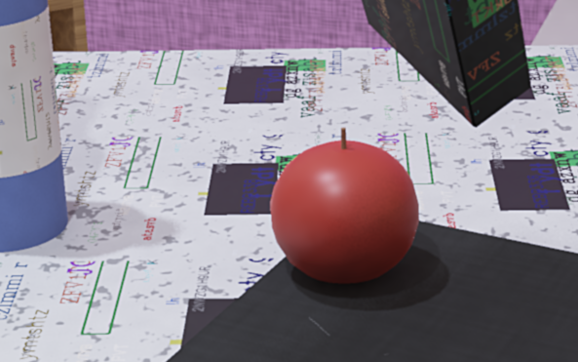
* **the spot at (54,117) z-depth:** 76.6 centimetres
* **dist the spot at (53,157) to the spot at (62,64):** 24.8 centimetres
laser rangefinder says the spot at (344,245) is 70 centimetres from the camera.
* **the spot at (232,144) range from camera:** 88.8 centimetres
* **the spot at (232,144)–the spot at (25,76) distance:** 17.3 centimetres
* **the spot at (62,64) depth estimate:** 101.4 centimetres
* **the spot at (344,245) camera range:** 70 centimetres
